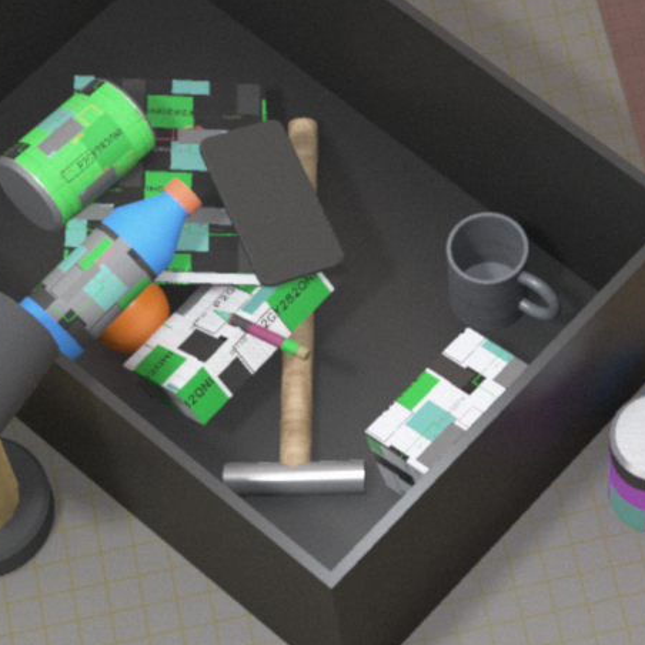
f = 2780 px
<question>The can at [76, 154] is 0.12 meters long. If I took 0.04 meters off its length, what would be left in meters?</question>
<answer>0.08 meters</answer>
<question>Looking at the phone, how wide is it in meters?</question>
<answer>~0.07 meters</answer>
